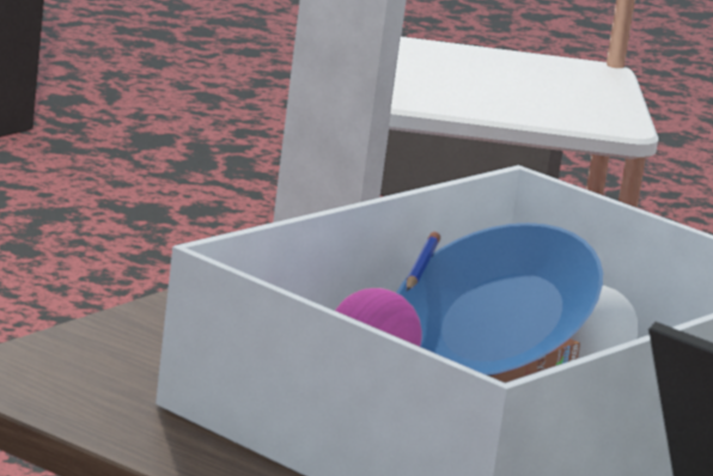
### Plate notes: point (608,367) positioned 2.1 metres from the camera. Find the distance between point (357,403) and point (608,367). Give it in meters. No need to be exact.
0.2 metres.

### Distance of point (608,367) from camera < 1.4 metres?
Nope.

